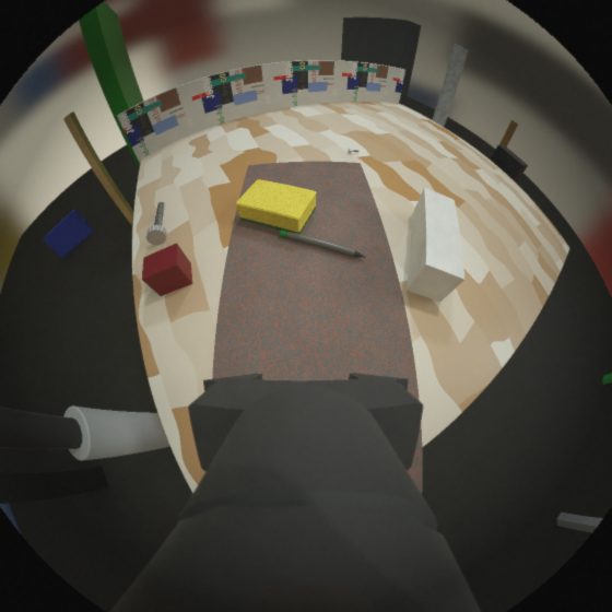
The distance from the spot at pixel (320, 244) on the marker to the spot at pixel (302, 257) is 33 mm.
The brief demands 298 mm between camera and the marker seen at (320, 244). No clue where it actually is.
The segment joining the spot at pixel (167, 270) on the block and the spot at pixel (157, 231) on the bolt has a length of 118 mm.
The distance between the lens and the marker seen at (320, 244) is 316 mm.
